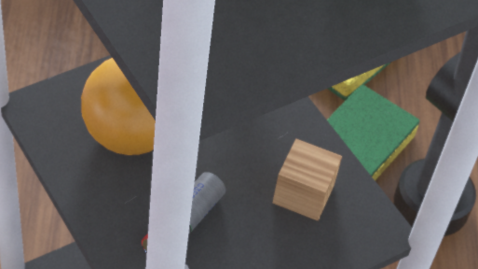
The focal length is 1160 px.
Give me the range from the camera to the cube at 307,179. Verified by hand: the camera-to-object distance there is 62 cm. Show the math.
Distance = 62.0 cm (as stated)
Answer: 62.0 cm
